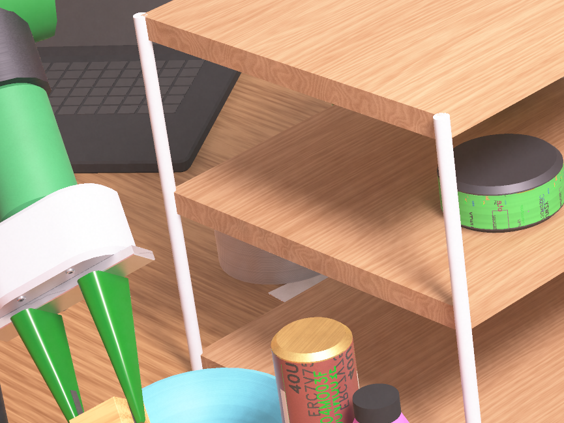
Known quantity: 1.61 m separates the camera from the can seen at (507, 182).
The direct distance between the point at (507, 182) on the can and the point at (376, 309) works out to 0.25 m.
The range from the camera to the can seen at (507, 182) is 1.61 m.
